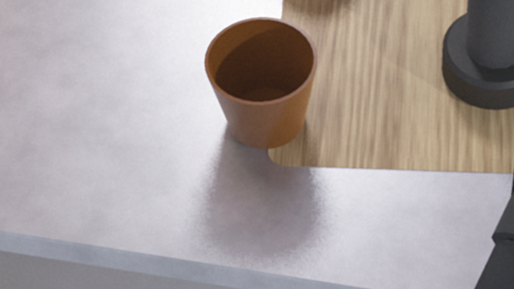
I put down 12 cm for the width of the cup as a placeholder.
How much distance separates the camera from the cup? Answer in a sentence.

That's 141 cm.

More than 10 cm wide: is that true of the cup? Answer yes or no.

no

